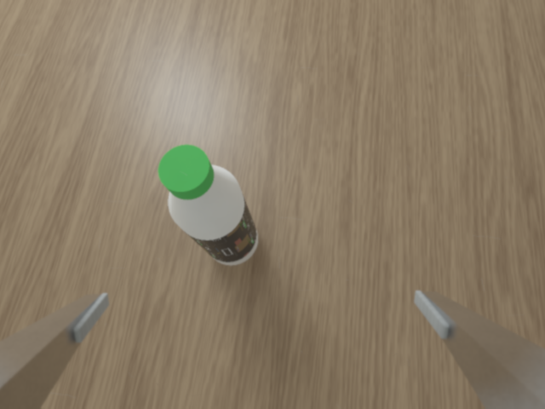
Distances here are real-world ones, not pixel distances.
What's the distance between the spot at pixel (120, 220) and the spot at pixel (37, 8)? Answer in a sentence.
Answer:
The segment joining the spot at pixel (120, 220) and the spot at pixel (37, 8) has a length of 344 mm.
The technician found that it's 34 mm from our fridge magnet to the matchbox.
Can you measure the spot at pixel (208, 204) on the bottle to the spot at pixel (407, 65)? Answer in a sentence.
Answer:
A string stretched from the spot at pixel (208, 204) on the bottle to the spot at pixel (407, 65) would measure 314 mm.
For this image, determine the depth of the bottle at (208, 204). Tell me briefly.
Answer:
The bottle at (208, 204) sits 228 mm from the camera.
